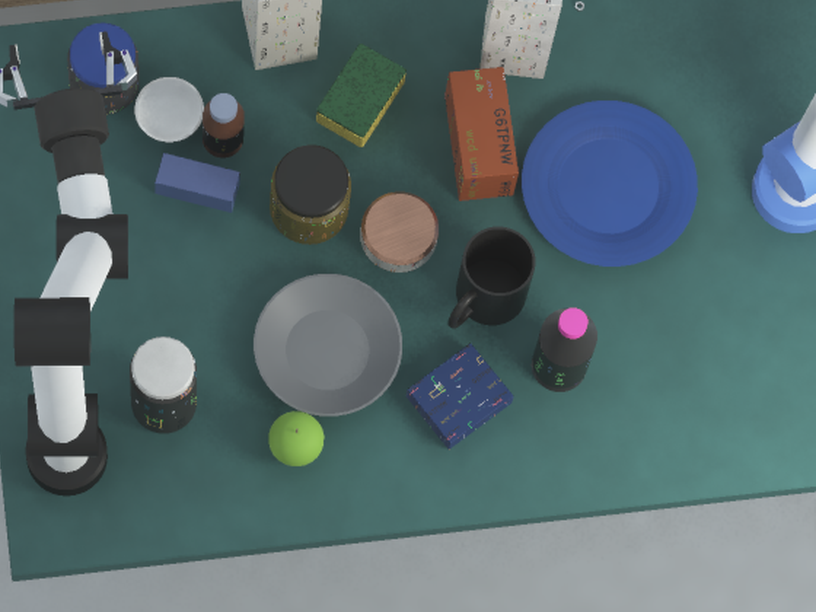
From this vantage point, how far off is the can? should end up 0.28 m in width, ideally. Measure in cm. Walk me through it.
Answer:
Physical span ≈ 8.5 cm
Opposite edges: (360, 232), (437, 232)
Span in the image = 437 − 360 = 77 px
Focal length ≈ 3790 px
Depth = focal length × physical span ÷ span in the image = 3790 × 8.5 ÷ 77 = 418.4 cm
